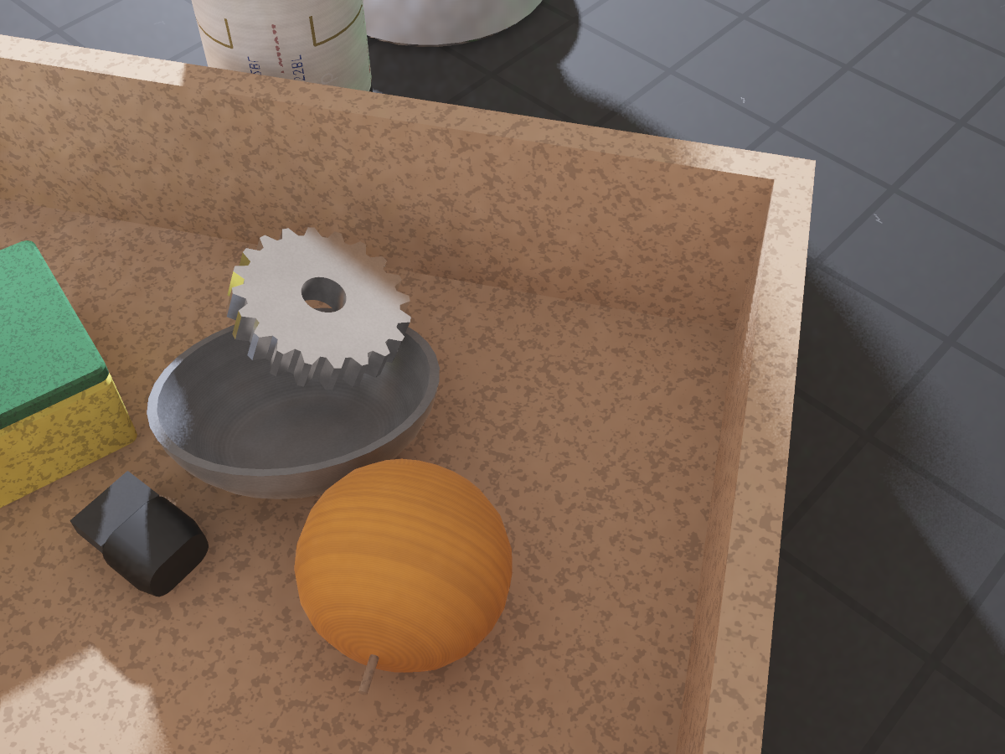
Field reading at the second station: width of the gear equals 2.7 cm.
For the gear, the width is 2.7 cm.
